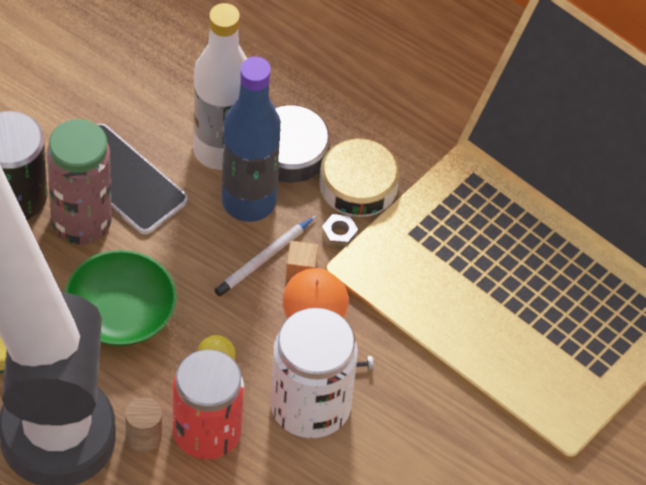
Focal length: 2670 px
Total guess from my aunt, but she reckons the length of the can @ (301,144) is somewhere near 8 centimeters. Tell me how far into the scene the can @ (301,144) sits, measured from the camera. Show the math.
True size ~ 8.4 cm
Edges: (302, 107), (305, 181)
Apparent size = sqrt((305 - 302)**2 + (181 - 107)**2) = 74 px
Depth = focal length * true size / apparent size = 2670 * 8.4 / 74 = 303.1 cm
